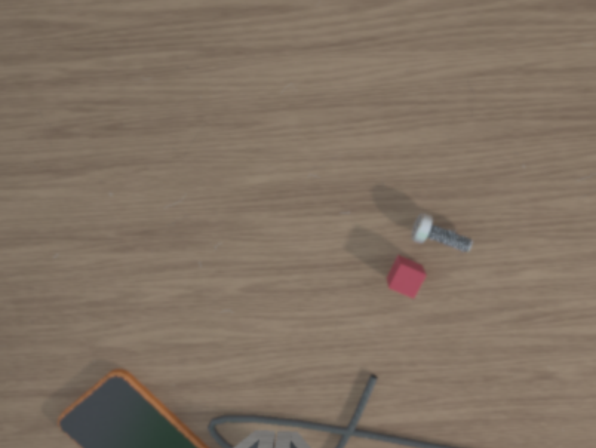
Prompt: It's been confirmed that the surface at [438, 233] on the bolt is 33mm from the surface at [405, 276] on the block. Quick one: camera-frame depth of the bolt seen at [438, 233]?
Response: about 356mm

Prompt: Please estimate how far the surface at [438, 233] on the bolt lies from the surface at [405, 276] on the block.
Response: 33mm

